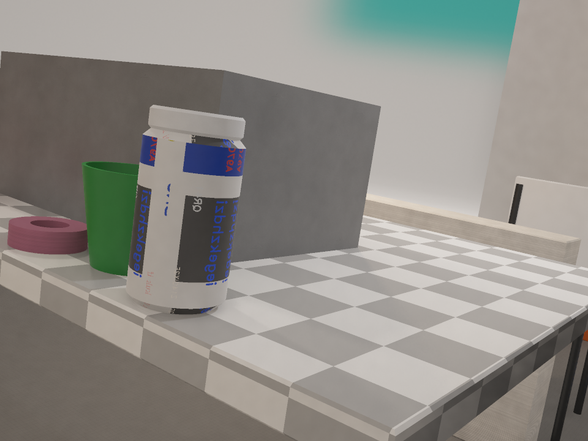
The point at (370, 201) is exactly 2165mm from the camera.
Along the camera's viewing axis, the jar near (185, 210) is 390mm out.
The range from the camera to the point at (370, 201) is 2165mm.
